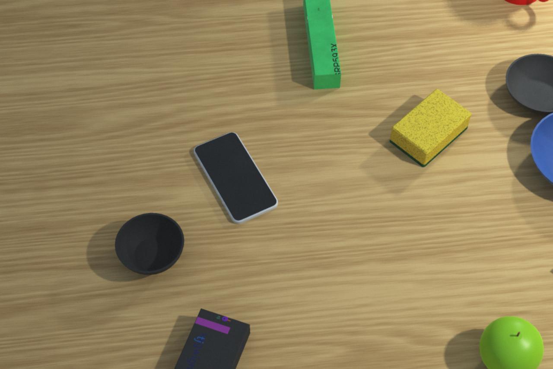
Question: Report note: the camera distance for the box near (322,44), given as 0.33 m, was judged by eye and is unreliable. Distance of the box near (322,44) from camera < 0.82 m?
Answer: No

